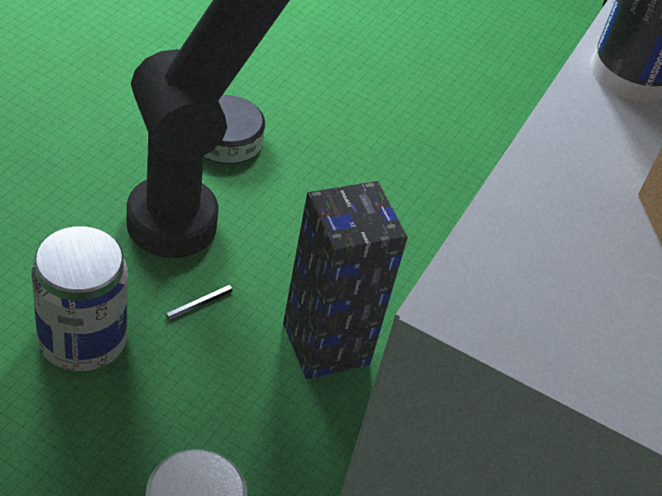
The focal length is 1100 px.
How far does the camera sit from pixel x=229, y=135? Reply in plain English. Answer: About 121.8 centimeters from the camera.
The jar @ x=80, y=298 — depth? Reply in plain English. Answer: 94.8 centimeters.
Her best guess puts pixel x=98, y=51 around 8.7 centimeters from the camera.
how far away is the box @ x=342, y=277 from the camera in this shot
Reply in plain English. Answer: About 95.3 centimeters.
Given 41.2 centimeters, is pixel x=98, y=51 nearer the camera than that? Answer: no
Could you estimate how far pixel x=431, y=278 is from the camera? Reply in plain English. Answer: About 67.8 centimeters.
